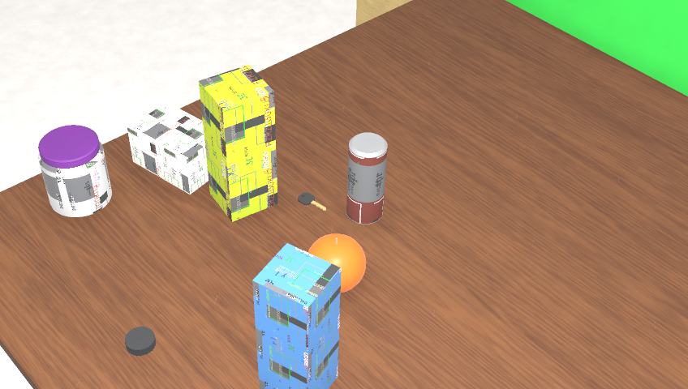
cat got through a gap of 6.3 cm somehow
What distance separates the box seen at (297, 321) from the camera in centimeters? Its depth is about 96.5 centimetres.
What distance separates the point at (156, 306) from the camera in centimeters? It's roughly 118.9 centimetres from the lens.
